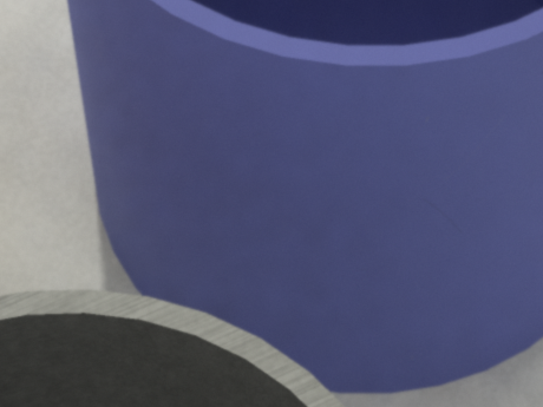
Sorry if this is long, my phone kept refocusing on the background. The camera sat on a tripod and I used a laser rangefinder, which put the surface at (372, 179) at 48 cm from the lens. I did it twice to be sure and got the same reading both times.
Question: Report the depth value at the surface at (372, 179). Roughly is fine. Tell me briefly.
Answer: Using the given value, 48 cm.

